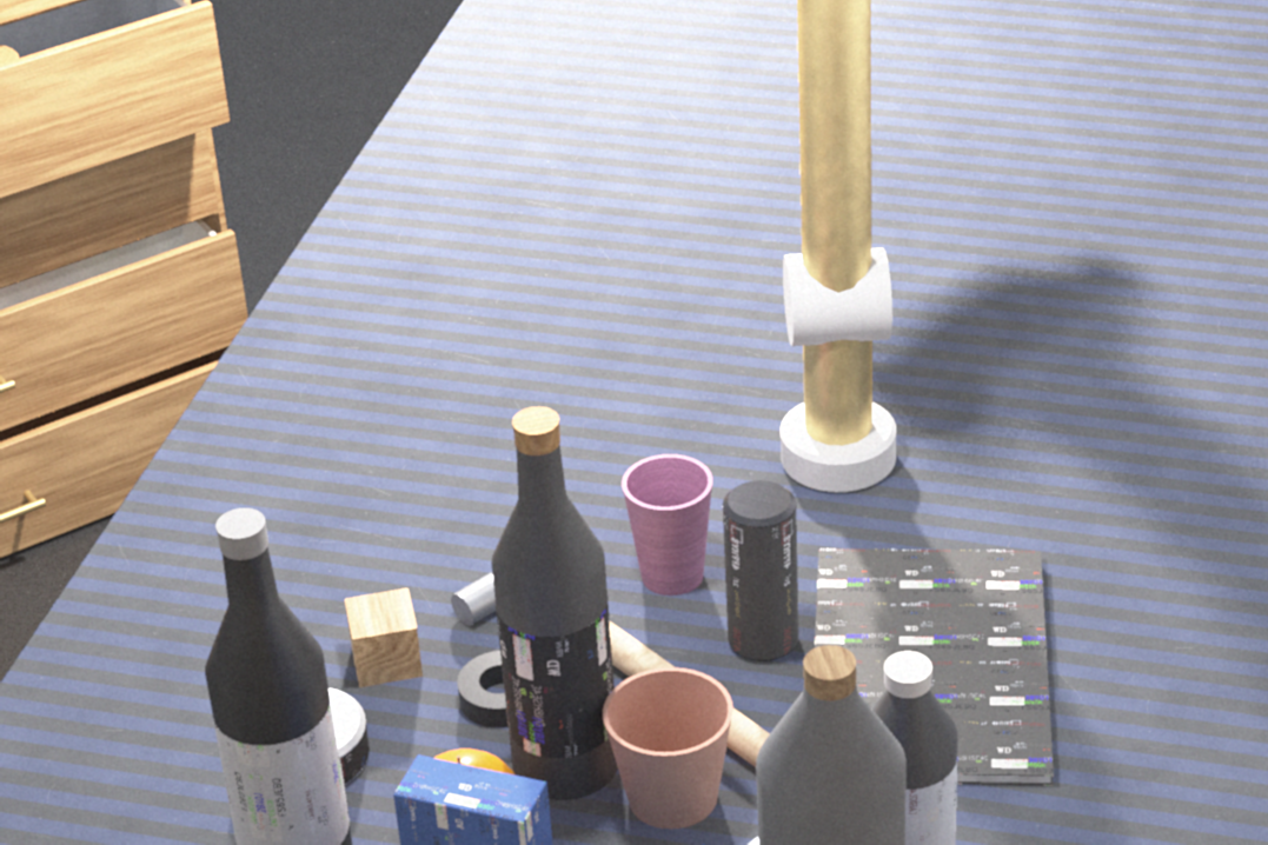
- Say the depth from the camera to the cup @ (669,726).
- about 1.96 m
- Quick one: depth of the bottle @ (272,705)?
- about 1.77 m
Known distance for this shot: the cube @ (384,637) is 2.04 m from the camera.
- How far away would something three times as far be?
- 6.12 m
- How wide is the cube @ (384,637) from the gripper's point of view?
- about 0.05 m
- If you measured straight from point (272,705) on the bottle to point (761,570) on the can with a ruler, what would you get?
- about 0.4 m
